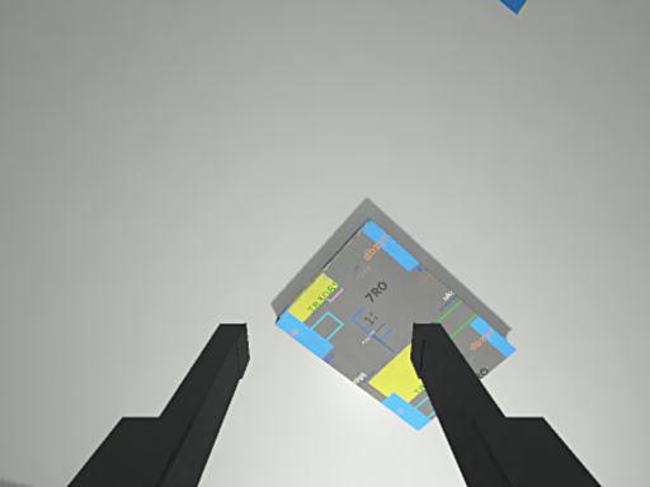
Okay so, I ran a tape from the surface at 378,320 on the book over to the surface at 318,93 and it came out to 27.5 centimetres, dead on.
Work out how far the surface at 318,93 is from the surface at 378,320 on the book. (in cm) 27.5 centimetres.
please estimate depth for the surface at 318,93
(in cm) 30.8 centimetres.
